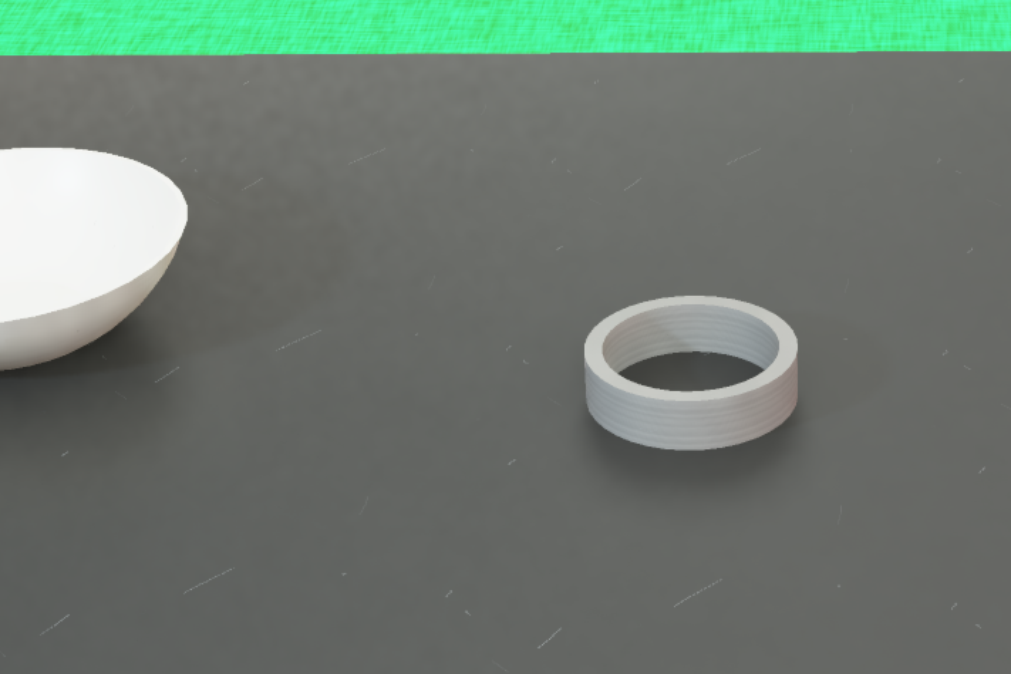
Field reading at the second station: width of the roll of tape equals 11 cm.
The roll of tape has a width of 11 cm.
